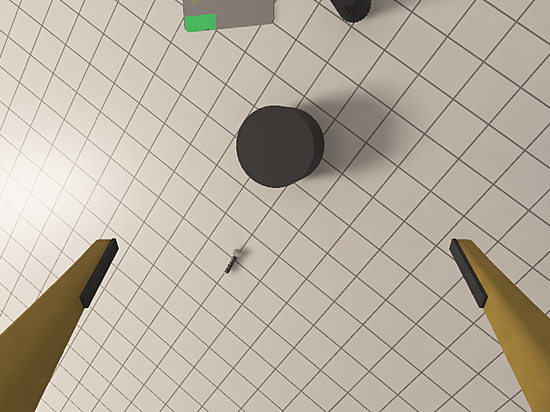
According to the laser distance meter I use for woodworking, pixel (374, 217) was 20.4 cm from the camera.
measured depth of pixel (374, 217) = 20.4 cm
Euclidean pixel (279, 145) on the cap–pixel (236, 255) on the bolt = 7.3 cm
